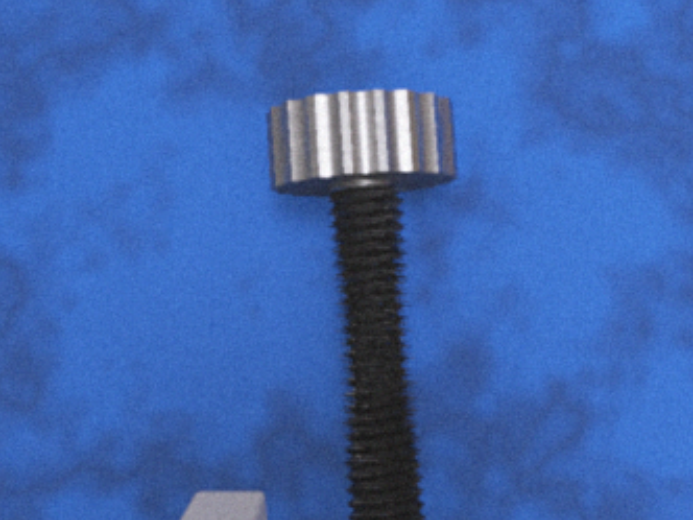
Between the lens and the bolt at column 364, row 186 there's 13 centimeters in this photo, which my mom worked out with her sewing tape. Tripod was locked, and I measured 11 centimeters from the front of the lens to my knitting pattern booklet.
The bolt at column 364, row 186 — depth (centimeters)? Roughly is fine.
13
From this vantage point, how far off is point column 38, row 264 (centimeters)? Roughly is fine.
14
